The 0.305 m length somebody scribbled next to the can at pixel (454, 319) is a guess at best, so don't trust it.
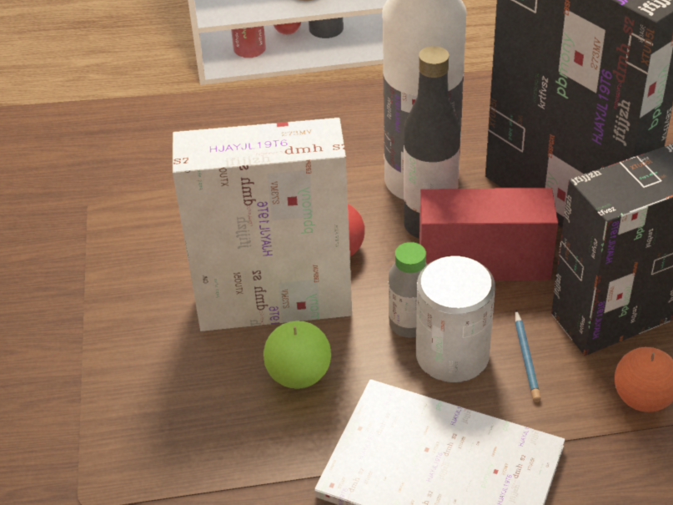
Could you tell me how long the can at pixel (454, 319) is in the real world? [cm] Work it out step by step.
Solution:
Distance ≈ 113.5 cm
Opposite edges: (453, 382), (456, 257)
Apparent span = √((456 − 453)² + (382 − 257)²) = 125 px
Focal length ≈ 1170 px
Actual span = distance × apparent span ÷ focal length = 113.5 × 125 ÷ 1170 = 12.1 cm
